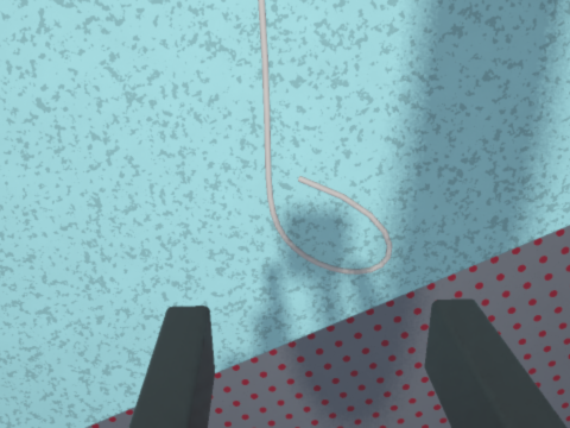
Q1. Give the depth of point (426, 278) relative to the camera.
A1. 0.409 meters

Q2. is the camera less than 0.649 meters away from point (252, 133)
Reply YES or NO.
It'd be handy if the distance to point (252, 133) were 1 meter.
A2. YES

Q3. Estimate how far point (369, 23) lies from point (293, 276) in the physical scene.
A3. 0.196 meters

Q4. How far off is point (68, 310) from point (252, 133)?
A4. 0.21 meters

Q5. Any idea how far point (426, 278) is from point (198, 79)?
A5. 0.239 meters

